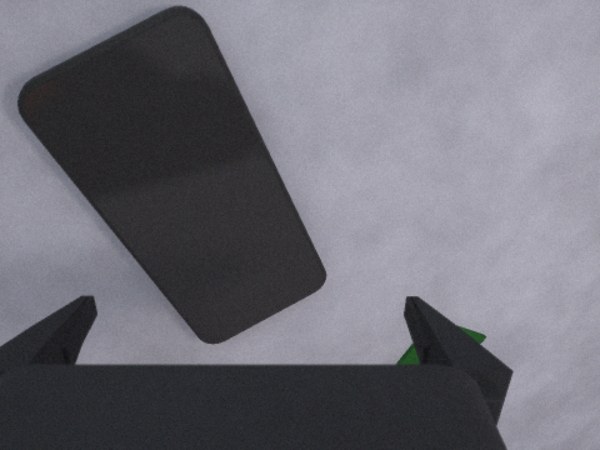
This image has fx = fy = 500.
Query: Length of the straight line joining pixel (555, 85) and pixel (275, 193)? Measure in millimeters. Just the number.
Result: 142
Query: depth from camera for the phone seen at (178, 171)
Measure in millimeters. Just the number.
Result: 186
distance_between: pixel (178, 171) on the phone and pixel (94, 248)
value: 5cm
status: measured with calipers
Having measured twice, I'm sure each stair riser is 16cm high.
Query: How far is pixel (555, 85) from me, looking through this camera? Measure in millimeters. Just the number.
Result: 235
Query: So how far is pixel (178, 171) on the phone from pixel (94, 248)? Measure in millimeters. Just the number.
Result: 50
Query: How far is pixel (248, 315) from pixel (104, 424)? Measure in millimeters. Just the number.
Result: 138
